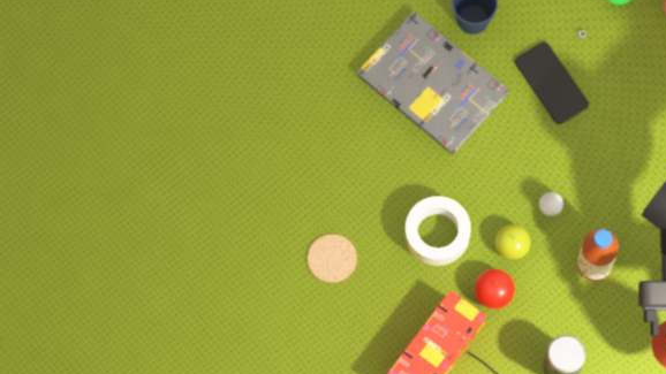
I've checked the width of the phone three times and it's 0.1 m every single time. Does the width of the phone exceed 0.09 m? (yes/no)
Yes.
